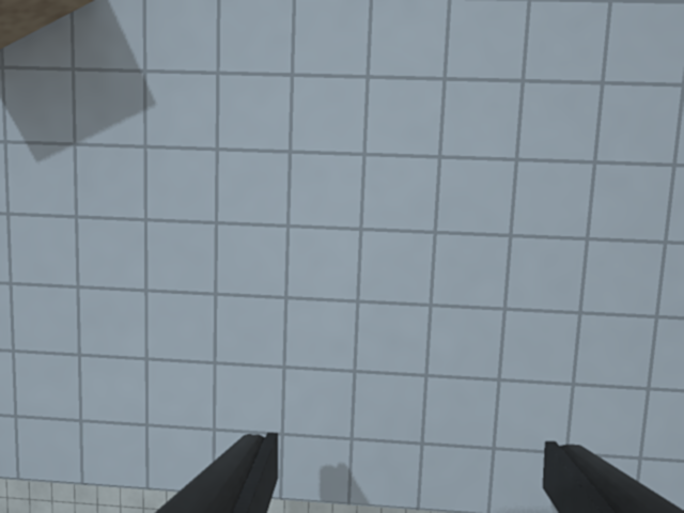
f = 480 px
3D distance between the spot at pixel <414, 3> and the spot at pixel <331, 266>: 6.7 cm
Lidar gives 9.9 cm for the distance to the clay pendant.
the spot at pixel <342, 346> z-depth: 12.5 cm
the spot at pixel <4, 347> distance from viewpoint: 13.1 cm
